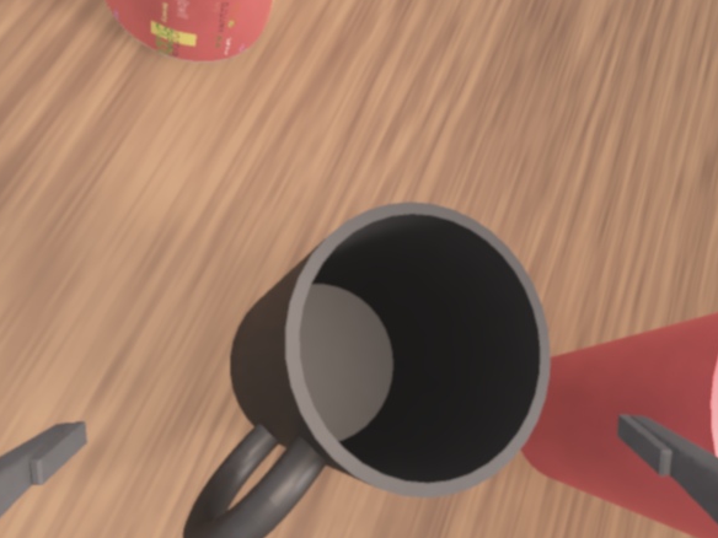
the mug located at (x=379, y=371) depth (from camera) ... 218 millimeters
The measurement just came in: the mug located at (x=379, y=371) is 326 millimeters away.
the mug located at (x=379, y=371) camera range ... 326 millimeters
